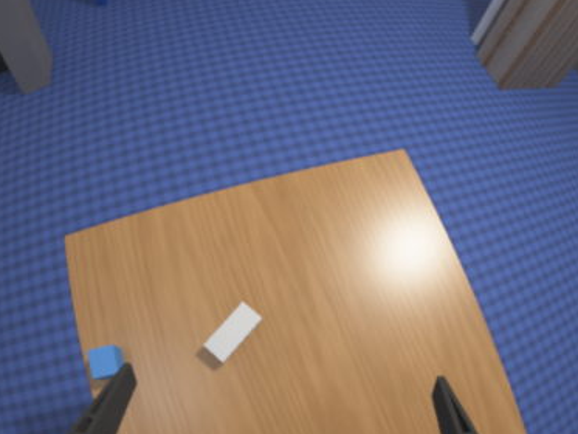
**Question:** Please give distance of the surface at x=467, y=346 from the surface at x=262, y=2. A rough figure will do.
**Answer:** 2.18m

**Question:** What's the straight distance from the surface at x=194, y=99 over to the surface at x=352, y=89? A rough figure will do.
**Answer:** 0.74m

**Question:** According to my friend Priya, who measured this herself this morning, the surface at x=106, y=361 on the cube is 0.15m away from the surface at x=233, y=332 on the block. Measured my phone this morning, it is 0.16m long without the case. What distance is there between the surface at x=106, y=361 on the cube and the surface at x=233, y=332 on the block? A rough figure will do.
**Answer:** 0.15m

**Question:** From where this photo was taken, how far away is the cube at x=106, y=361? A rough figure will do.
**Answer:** 0.38m

